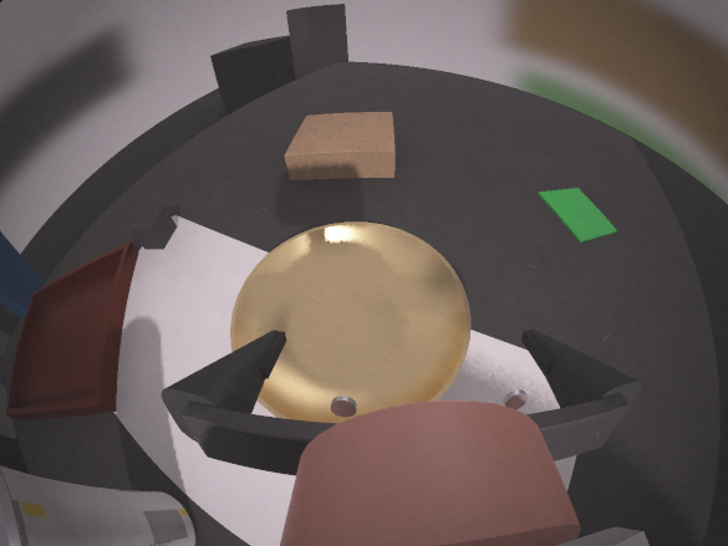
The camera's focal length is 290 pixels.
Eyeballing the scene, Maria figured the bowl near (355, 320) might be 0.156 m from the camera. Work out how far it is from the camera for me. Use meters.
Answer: about 0.2 m
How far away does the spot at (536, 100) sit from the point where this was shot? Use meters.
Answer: about 0.525 m
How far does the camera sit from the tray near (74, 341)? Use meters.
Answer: about 0.191 m
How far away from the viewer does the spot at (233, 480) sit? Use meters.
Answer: about 0.136 m
